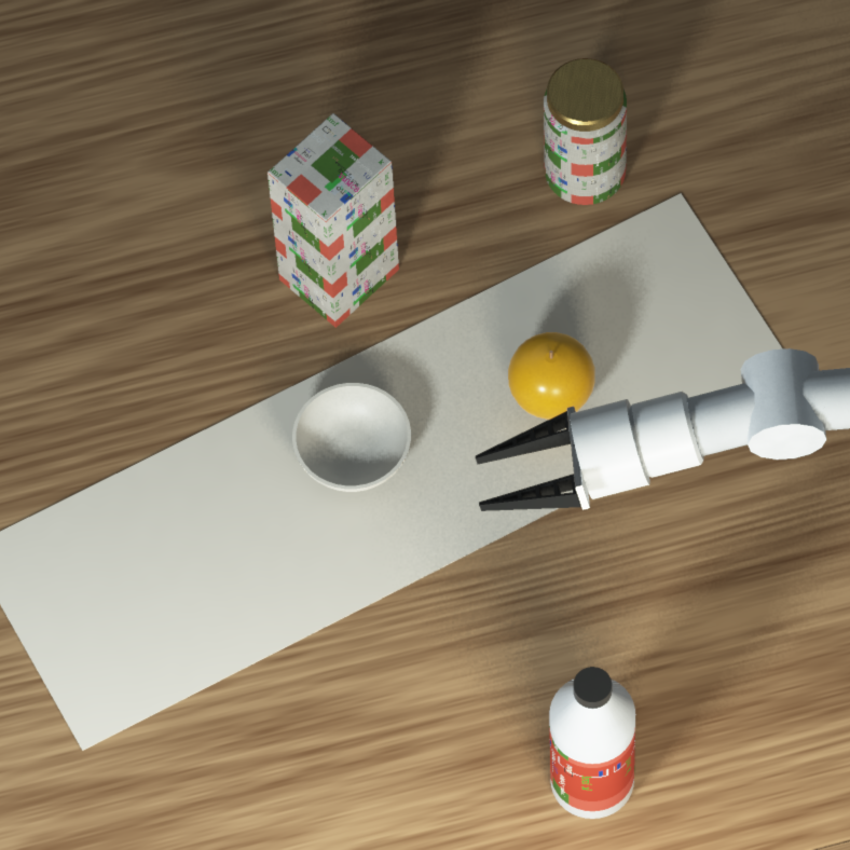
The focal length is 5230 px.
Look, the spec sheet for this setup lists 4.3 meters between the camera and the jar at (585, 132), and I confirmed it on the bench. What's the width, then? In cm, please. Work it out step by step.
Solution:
Distance from the camera ≈ 430.0 cm, as given
Edge pixels: (544, 131), (626, 131)
Size in the image = 626 - 544 = 82 px
Actual size = distance from the camera · size in the image / focal length = 430.0 · 82 / 5230 = 6.7 cm
